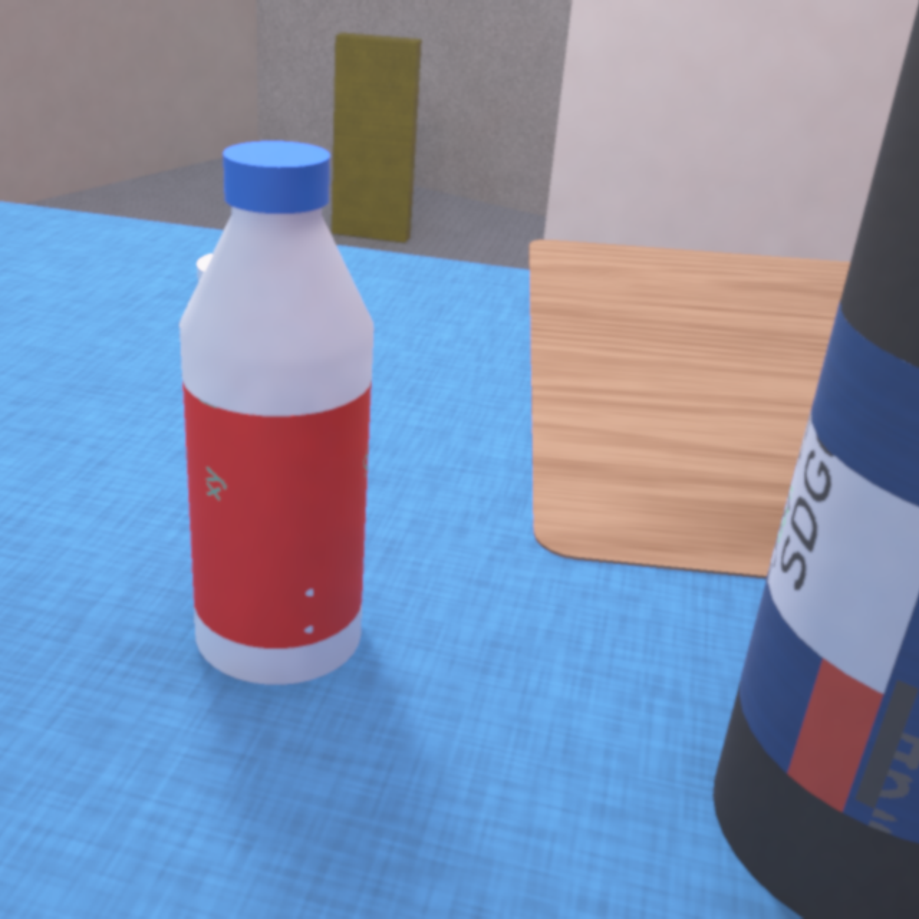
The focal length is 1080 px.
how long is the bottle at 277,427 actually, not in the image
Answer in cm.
Maybe 17.3 cm.
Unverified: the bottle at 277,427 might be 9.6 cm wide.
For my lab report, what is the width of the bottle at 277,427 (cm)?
I'd estimate 5.6 cm.
